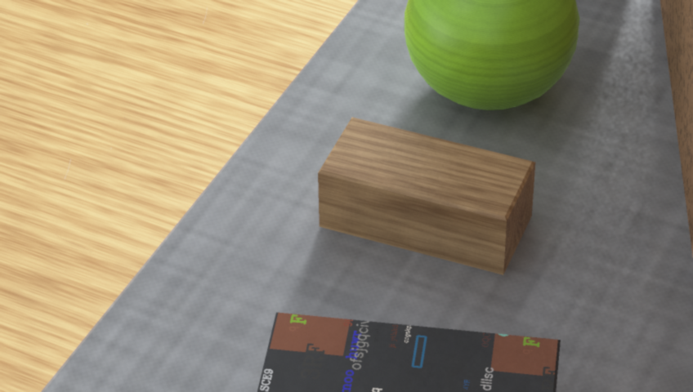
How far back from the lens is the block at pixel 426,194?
About 65.2 centimetres.
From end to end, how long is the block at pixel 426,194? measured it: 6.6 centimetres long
6.6 centimetres.
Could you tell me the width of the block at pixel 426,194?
About 3.5 centimetres.
